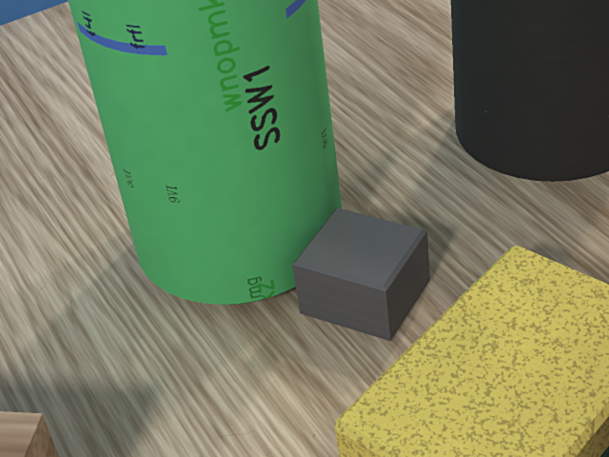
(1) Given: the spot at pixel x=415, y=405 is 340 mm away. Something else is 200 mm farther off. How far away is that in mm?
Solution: That would be 540 mm.
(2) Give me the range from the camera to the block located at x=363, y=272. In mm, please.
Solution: The camera is 384 mm from the block located at x=363, y=272.
